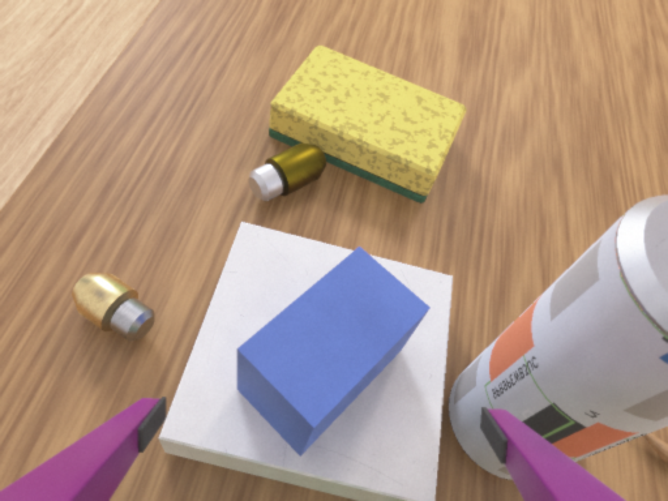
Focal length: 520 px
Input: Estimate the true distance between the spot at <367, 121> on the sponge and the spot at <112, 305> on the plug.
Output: approx. 16.5 cm
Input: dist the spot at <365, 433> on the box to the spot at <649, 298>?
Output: approx. 11.7 cm
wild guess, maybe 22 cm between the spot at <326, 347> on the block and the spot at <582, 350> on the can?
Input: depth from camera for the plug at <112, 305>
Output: approx. 21.9 cm
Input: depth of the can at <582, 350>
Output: approx. 14.4 cm
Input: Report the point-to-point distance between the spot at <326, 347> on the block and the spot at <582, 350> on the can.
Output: approx. 7.7 cm
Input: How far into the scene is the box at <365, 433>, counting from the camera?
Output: approx. 20.2 cm
